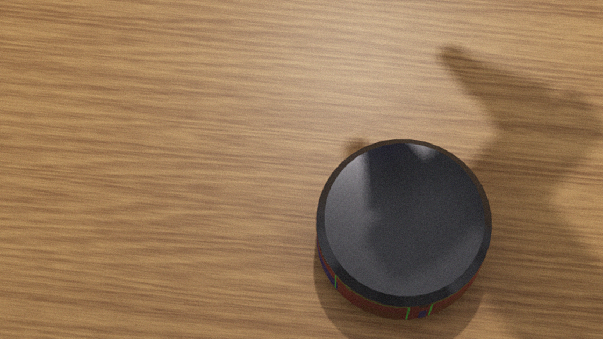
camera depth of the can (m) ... 0.574
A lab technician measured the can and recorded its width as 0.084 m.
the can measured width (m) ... 0.084
